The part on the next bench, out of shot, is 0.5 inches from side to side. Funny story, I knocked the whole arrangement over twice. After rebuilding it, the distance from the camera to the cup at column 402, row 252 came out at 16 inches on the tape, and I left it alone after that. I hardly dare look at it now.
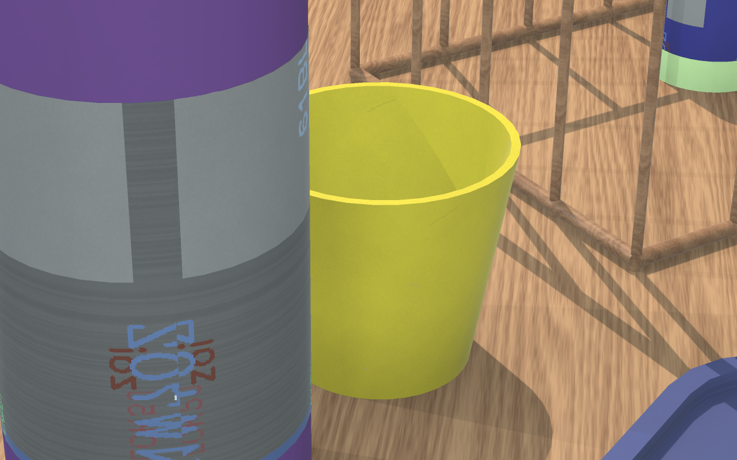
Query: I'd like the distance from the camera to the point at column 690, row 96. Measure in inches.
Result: Approximately 23.4 inches.
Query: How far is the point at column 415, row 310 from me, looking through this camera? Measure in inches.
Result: Approximately 16.5 inches.
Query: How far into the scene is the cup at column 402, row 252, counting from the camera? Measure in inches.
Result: 16 inches.
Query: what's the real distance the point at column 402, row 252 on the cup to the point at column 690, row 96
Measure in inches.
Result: Approximately 8.6 inches.
